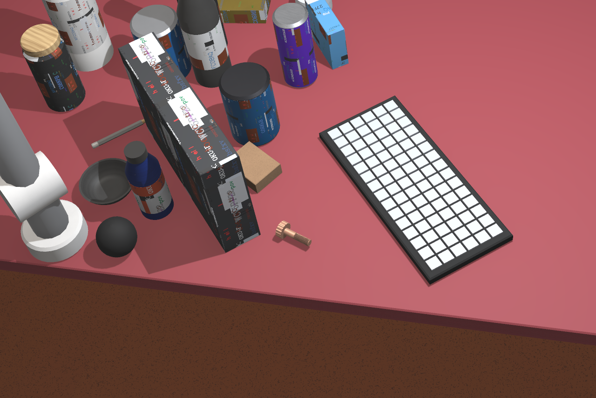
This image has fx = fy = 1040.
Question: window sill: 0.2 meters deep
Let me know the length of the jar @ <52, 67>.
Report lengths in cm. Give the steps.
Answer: Depth ≈ 158.1 cm
Opposite edges: (33, 26), (72, 109)
Span in pixels = √((72 - 33)² + (109 - 26)²) = 92 px
Actual span = depth × span in pixels / focal length = 158.1 × 92 / 1040 = 14.0 cm
